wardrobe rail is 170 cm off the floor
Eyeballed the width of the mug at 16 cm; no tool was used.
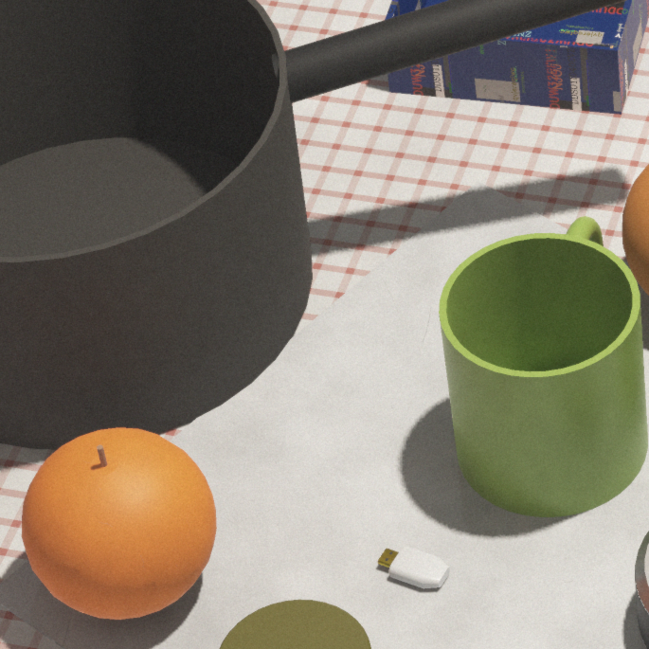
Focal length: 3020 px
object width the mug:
7.9 cm
